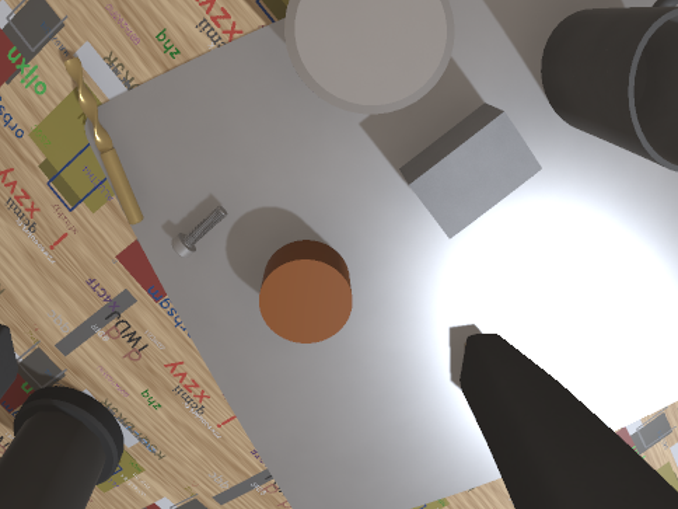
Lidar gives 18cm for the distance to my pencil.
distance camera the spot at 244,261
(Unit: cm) 37.1
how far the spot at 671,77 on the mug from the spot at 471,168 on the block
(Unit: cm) 14.1
